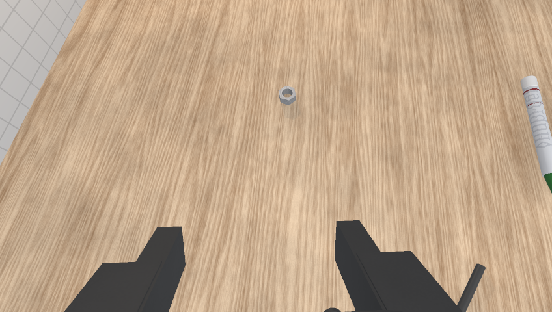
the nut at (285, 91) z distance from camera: 319 millimeters
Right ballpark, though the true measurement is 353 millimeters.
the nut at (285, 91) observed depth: 353 millimeters
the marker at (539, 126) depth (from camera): 305 millimeters
